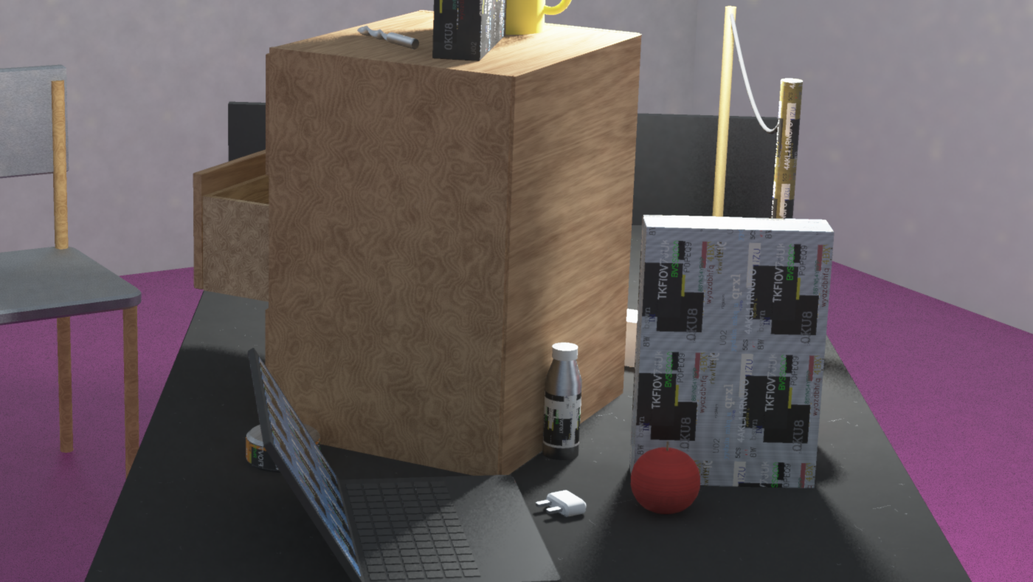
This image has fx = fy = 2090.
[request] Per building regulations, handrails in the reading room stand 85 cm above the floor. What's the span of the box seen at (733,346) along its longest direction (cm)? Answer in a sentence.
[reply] It comes to about 31 cm.
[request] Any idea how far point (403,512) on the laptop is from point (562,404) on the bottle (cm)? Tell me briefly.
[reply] roughly 28 cm
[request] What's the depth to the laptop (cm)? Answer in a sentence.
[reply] The camera is 227 cm from the laptop.
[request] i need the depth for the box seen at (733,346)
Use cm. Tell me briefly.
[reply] Roughly 236 cm from the viewpoint.
